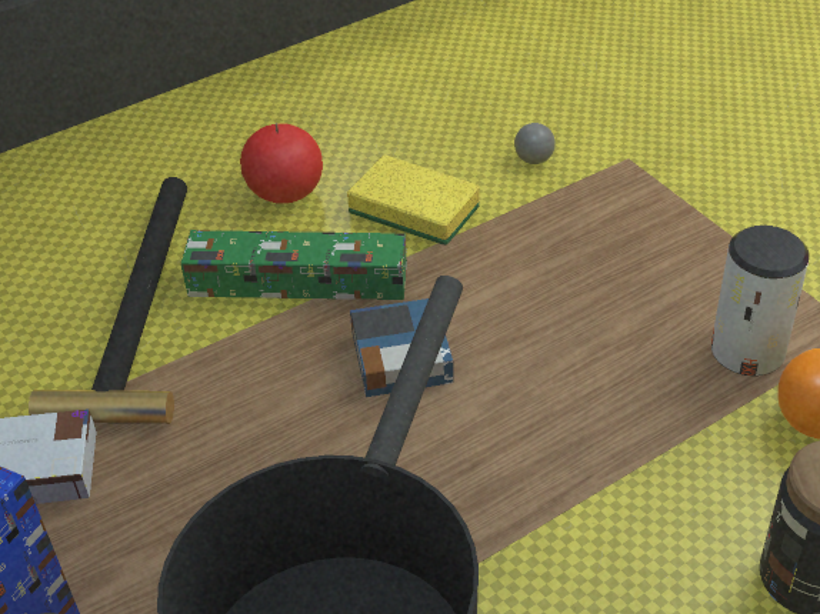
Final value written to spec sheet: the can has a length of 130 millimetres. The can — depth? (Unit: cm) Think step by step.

Actual size = 13.0 cm (as stated)
Edge pixels: (742, 373), (774, 226)
Size in pixels = √((774 - 742)² + (373 - 226)²) = 150 px
Focal length ≈ 1230 px
Depth = focal length × actual size / size in pixels = 1230 × 13.0 / 150 = 106.6 cm
